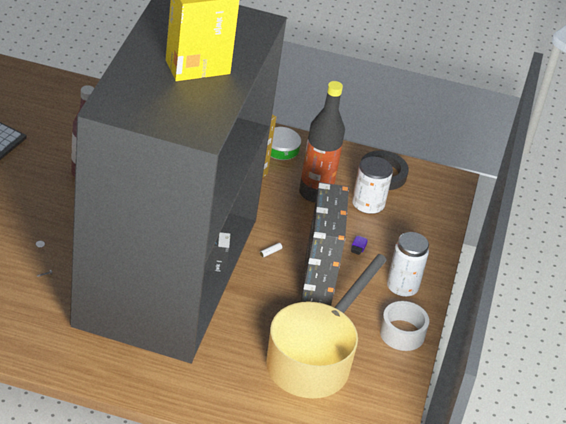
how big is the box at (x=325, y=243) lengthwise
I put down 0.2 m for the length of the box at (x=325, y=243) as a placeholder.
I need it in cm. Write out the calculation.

Depth ≈ 298.7 cm
Edge pixels: (315, 301), (336, 185)
Apparent size = √((336 − 315)² + (301 − 185)²) = 118 px
Focal length ≈ 1470 px
Physical size = depth × apparent size / focal length = 298.7 × 118 / 1470 = 24.0 cm
